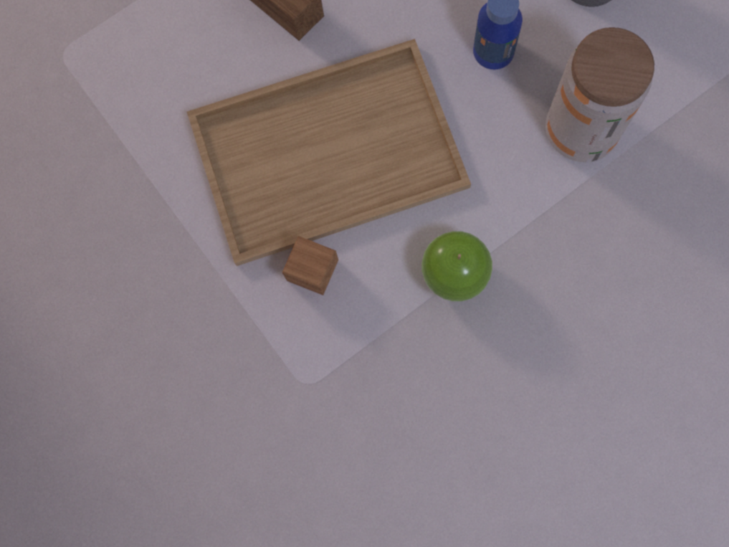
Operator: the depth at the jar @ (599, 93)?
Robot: About 0.753 meters
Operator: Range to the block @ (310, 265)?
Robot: About 0.841 meters
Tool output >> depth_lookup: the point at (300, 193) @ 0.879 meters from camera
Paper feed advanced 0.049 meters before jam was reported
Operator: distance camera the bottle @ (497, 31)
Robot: About 0.836 meters
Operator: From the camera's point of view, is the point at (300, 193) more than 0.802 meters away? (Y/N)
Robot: Y
